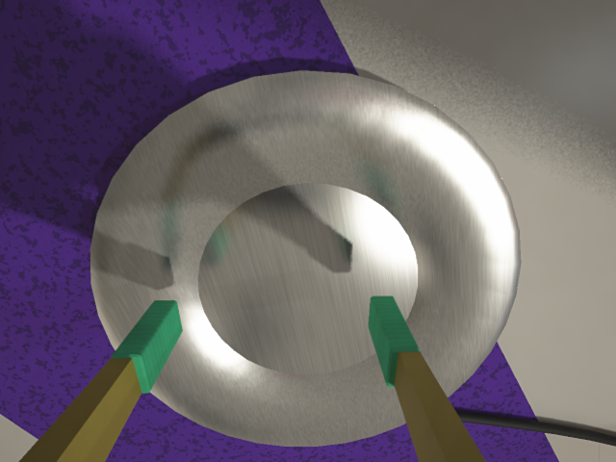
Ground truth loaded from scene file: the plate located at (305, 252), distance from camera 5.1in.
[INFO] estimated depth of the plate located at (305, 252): 5.1in
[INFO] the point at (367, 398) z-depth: 6in
